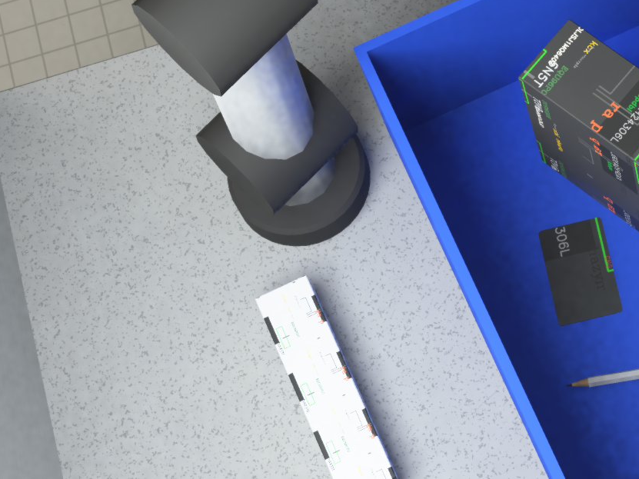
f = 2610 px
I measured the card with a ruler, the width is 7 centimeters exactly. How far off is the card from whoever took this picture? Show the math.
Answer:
Actual size ≈ 7.0 cm, as given
Edge pixels: (548, 279), (611, 264)
Apparent size = √((611 − 548)² + (279 − 264)²) = 65 px
Depth = focal length × actual size / apparent size = 2610 × 7.0 / 65 = 281.1 cm
